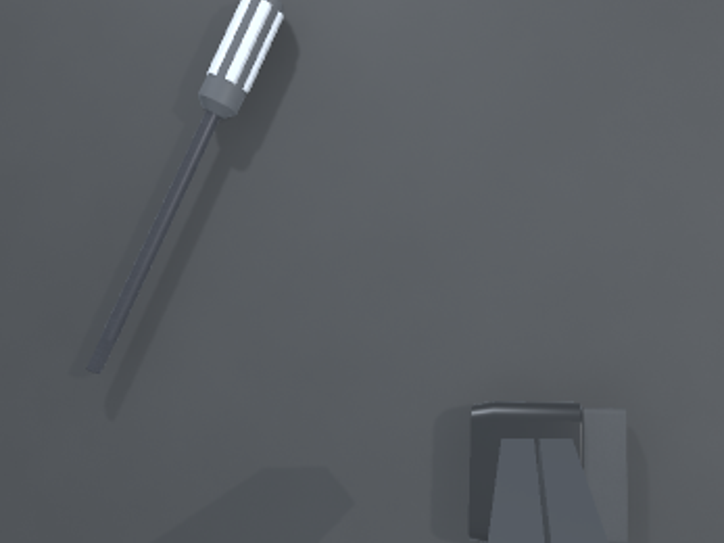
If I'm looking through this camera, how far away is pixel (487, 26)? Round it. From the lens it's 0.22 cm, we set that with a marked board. About 0.22 metres, going by the photo. Is 0.22 cm a typo?
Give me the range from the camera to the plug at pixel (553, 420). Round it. around 0.18 metres
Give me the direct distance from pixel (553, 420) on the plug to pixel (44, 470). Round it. around 0.15 metres
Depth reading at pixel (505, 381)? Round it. around 0.2 metres
